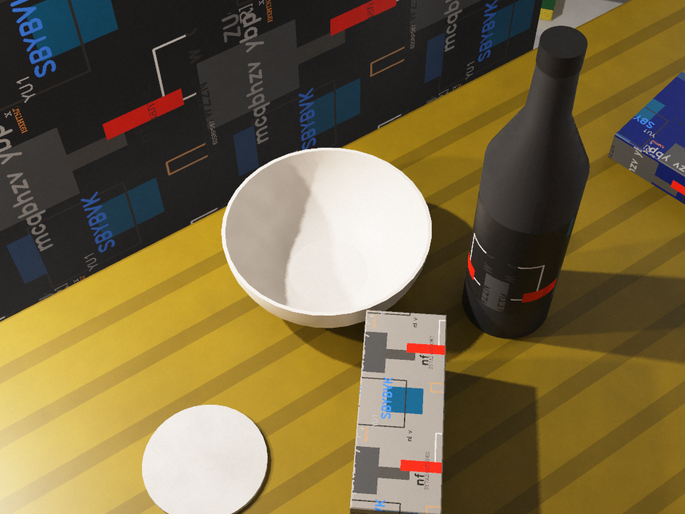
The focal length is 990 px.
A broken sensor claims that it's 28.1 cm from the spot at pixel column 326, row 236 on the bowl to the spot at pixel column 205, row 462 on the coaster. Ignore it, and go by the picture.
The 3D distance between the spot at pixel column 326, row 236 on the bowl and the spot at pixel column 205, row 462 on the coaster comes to 23.9 cm.
